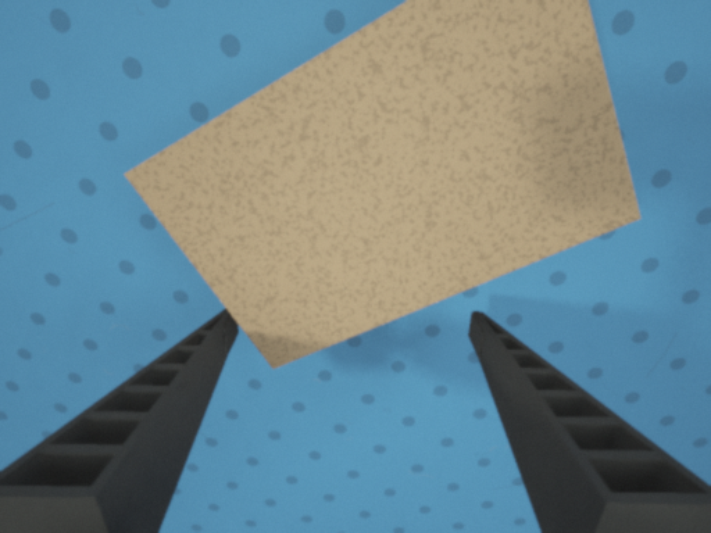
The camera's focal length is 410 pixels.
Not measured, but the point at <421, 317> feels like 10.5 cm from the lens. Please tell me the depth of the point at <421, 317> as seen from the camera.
approximately 19.1 cm

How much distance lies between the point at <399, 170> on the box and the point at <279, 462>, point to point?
approximately 19.8 cm

